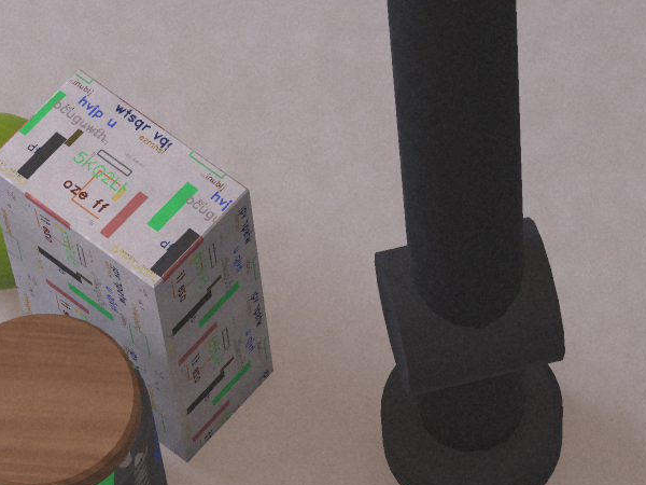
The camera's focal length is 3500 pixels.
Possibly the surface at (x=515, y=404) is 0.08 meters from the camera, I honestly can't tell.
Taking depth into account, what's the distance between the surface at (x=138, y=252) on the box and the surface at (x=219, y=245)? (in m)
Somewhere around 0.04 meters.
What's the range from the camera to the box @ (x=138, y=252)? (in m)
It's about 1.39 meters away.
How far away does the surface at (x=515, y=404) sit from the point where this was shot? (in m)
1.46 meters.
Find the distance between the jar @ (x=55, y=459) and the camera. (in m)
1.4 meters, roughly.
